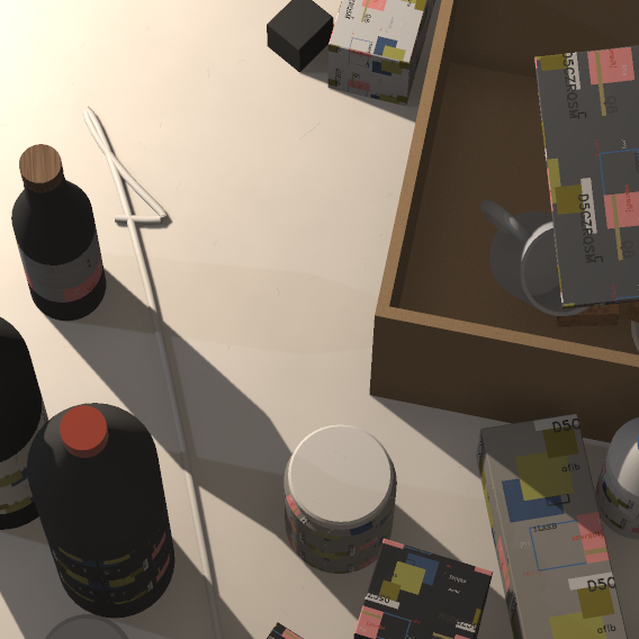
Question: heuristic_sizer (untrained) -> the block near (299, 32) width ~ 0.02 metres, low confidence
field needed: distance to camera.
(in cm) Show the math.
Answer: True size ≈ 5.0 cm
Edges: (278, 53), (322, 9)
Size in the image = √((322 − 278)² + (53 − 9)²) = 62 px
Focal length ≈ 2580 px
Depth = focal length × true size / size in the image = 2580 × 5.0 / 62 = 208.1 cm
